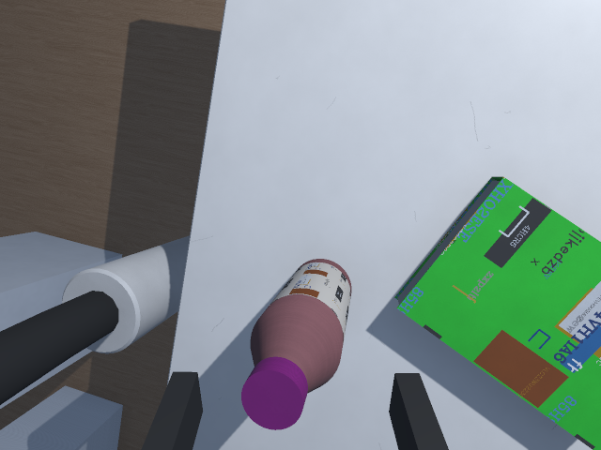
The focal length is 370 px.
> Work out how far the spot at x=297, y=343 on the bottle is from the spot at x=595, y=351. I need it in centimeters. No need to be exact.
About 24 cm.
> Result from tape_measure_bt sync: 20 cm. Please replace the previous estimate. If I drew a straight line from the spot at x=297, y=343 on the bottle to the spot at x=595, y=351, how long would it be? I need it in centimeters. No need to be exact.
20 cm.
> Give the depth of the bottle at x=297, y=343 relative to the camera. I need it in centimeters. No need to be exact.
About 16 cm.
